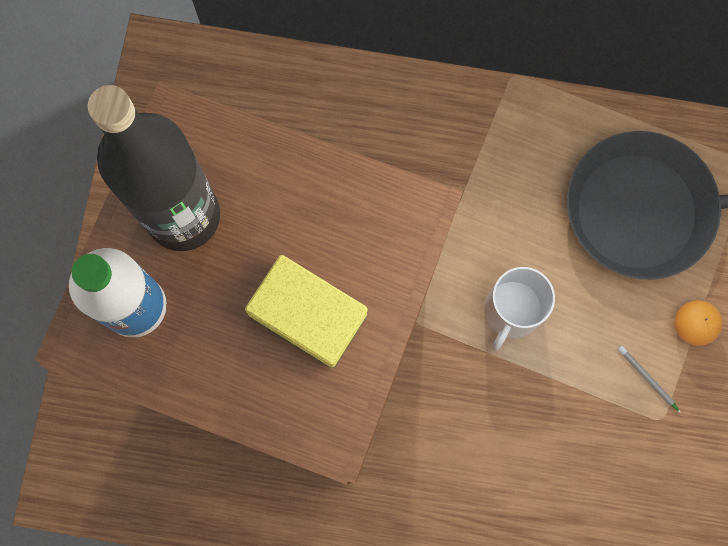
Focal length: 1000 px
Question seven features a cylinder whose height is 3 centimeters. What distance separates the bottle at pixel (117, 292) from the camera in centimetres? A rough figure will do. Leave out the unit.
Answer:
85
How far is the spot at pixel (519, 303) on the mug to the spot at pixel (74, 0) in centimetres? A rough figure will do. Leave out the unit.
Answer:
138
